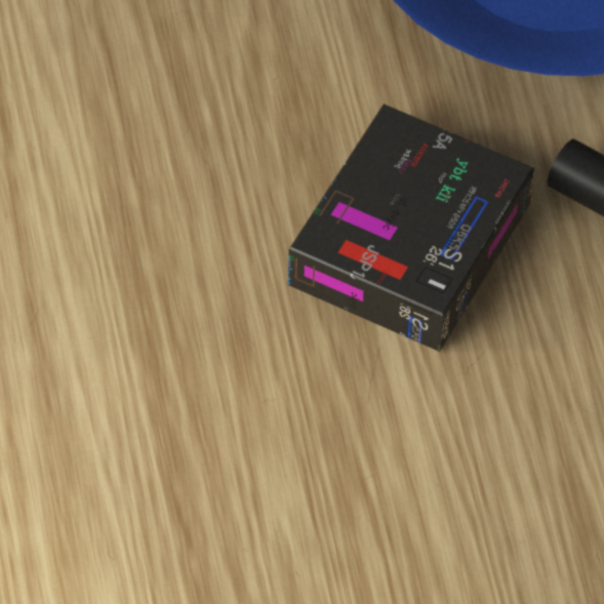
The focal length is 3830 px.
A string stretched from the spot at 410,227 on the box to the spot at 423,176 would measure 3 cm.
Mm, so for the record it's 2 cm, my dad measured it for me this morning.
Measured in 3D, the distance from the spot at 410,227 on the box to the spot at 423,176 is 2 cm.
